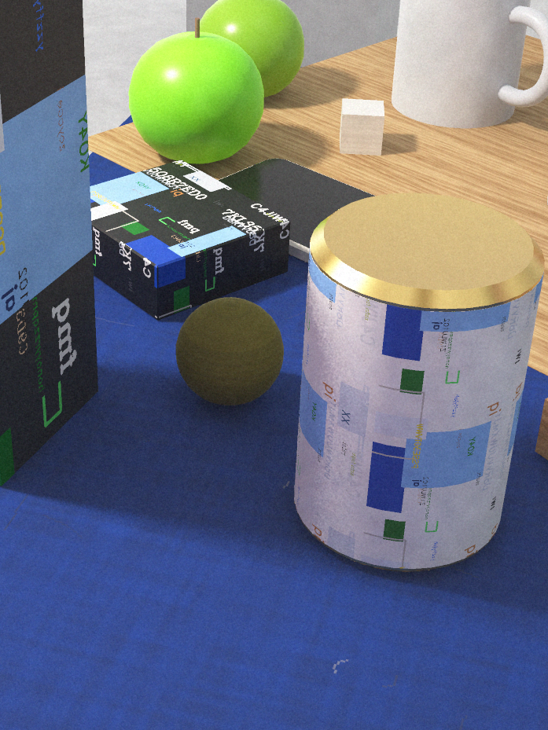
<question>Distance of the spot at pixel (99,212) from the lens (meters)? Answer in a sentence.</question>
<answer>It's roughly 0.597 metres from the lens.</answer>
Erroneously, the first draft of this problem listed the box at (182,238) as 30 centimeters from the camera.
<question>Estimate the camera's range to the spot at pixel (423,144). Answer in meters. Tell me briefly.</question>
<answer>Close to 0.748 metres.</answer>
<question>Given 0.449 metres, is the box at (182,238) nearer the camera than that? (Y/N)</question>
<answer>N</answer>
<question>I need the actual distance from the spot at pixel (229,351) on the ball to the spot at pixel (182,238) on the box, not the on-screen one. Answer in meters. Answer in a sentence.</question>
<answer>The distance is about 0.104 metres.</answer>
